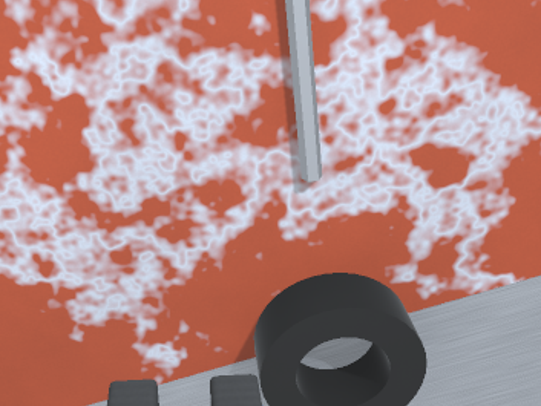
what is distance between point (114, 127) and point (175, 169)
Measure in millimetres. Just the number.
24
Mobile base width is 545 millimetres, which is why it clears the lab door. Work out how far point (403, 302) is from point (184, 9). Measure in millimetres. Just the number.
130
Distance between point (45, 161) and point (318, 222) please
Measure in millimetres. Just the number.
91
